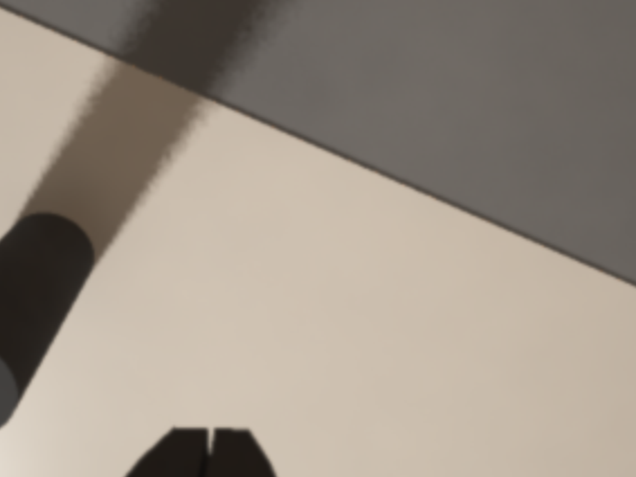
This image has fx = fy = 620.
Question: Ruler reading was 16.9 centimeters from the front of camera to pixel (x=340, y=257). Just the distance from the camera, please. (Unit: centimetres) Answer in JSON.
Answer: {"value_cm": 16.9}

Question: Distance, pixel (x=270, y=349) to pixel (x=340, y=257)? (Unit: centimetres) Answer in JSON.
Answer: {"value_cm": 3.5}

